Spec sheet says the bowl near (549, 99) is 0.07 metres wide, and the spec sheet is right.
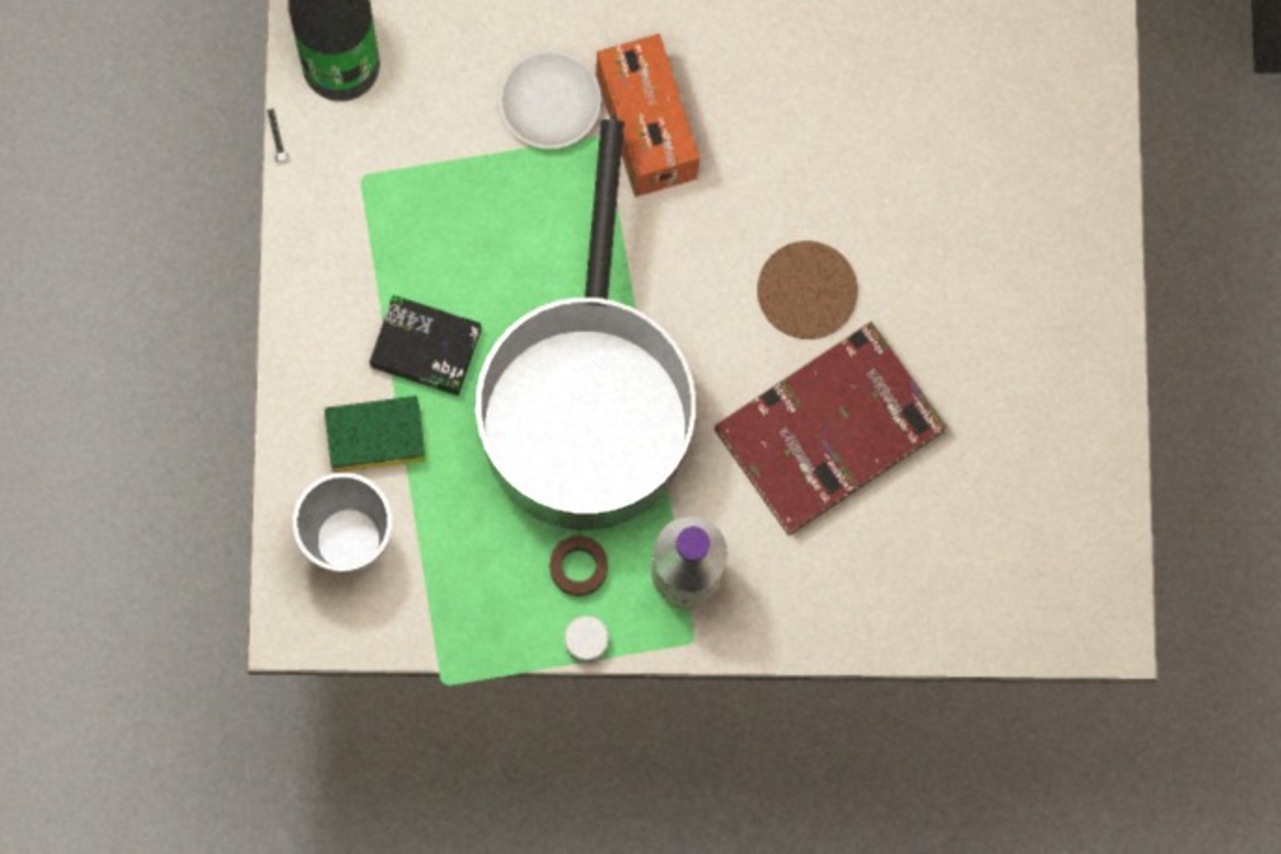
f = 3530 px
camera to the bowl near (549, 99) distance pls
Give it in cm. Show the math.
Real size ≈ 7.0 cm (from the question)
Edge pixels: (500, 99), (599, 99)
Size in pixels = 599 - 500 = 99 px
Depth = focal length · real size / size in pixels = 3530 · 7.0 / 99 = 249.6 cm
